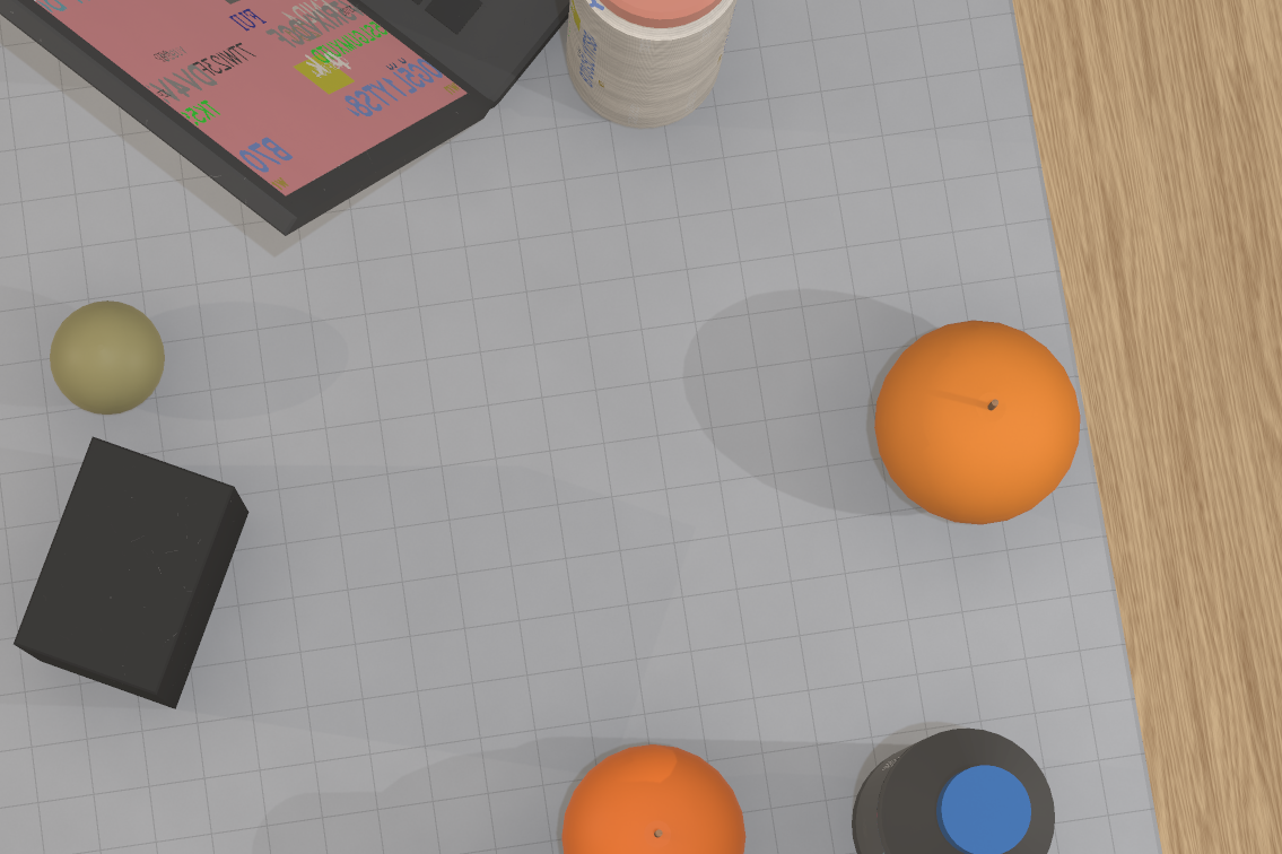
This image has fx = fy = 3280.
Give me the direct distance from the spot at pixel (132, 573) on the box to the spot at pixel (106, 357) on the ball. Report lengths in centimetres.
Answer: 9 cm
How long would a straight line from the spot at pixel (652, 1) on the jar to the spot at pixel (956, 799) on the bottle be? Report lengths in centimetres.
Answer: 29 cm
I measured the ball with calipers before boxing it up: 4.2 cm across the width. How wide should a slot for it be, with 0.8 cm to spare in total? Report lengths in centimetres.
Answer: 5 cm
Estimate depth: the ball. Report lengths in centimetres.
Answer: 121.6 cm
